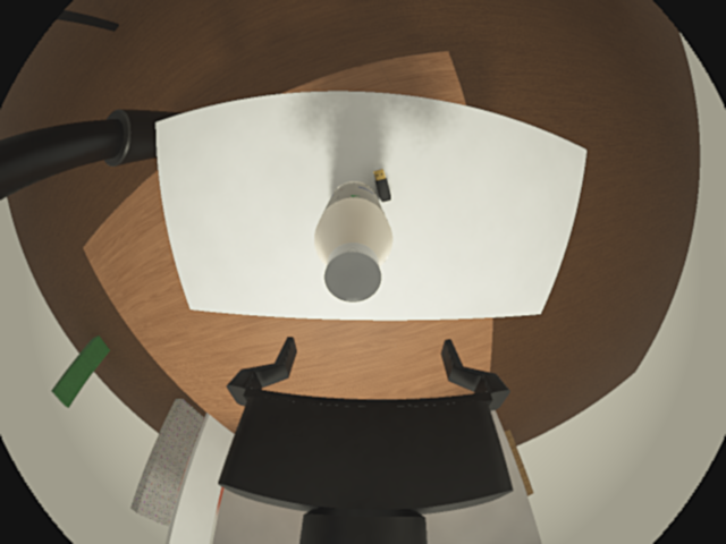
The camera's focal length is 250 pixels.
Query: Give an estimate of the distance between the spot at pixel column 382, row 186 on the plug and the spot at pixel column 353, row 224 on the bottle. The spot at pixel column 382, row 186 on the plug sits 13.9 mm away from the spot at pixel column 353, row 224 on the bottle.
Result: That 13.9 mm doesn't fit this picture. I'd estimate 13.9 centimeters.
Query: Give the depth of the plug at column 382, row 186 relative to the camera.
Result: 26.5 centimeters
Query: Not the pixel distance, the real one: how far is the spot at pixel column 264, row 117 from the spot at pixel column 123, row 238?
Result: 33.3 centimeters
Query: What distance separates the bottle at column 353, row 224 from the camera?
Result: 14.8 centimeters
